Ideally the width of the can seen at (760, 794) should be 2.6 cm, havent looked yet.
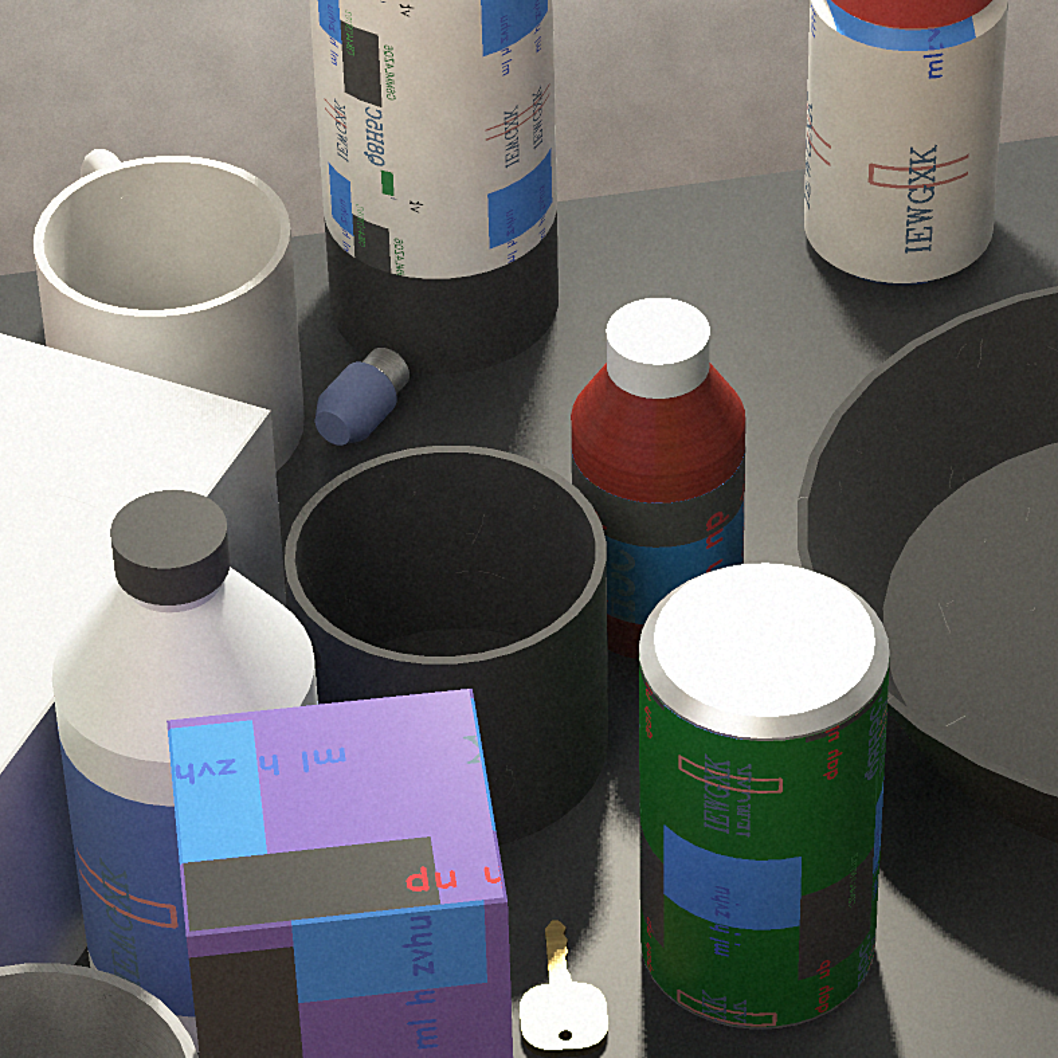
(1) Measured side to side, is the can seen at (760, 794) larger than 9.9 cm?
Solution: No.
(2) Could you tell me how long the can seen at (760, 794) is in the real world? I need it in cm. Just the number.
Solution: 13.2
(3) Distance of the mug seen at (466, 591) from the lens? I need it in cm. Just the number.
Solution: 129.7
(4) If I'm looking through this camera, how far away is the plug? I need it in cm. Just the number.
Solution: 136.6
